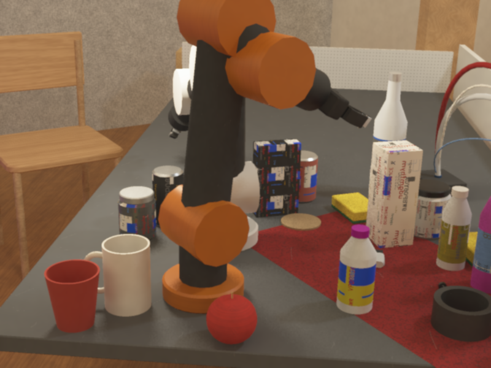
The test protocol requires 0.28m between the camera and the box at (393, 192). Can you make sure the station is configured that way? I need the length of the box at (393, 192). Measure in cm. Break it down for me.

Depth ≈ 145.5 cm
Endpoints: (389, 247), (398, 141)
Size in the image = √((398 − 389)² + (247 − 141)²) = 106 px
Focal length ≈ 720 px
Physical size = depth × size in the image ÷ focal length = 145.5 × 106 ÷ 720 = 21.4 cm
